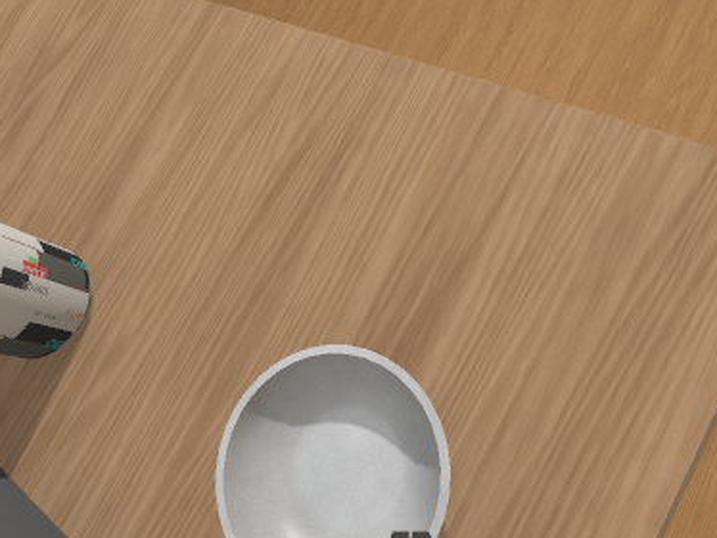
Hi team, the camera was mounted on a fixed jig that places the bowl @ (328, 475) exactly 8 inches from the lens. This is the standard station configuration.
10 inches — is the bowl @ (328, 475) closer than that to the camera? yes
